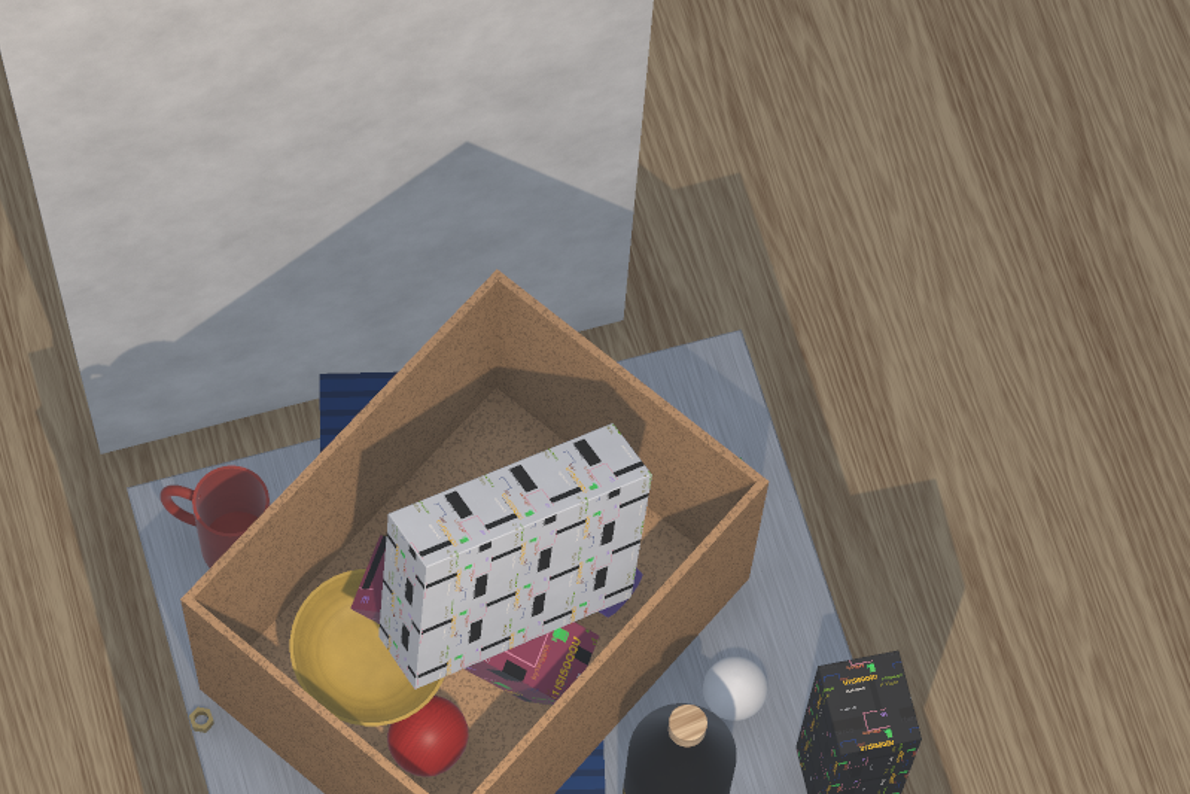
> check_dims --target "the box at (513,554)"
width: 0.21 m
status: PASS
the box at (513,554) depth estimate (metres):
2.52
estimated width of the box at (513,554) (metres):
0.21
